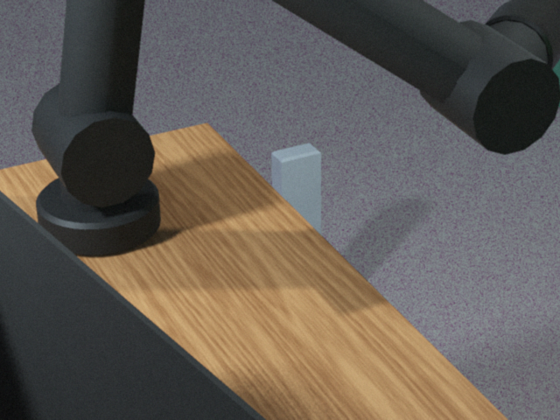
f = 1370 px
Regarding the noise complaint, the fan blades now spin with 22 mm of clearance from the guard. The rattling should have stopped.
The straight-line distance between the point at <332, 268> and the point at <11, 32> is 2455 mm.
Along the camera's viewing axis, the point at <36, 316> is 904 mm out.
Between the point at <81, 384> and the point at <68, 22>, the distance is 411 mm.
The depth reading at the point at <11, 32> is 3505 mm.
